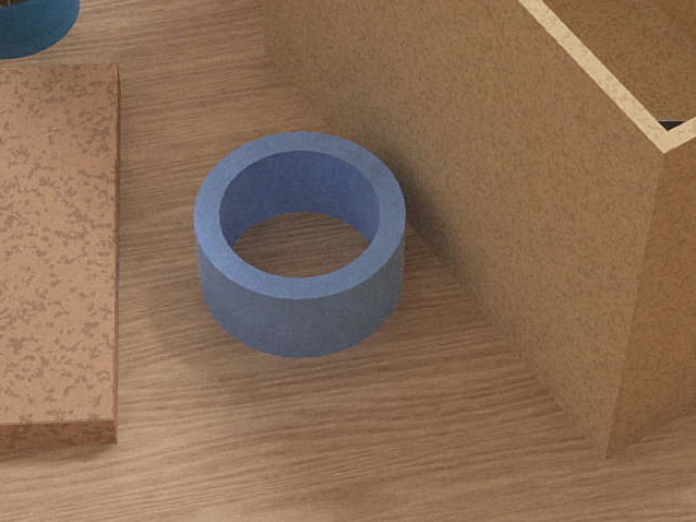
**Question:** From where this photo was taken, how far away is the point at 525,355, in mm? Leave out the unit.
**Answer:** 977

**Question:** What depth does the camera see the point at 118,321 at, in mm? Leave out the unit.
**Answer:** 994

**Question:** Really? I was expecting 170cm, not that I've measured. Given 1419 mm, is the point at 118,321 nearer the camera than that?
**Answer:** yes

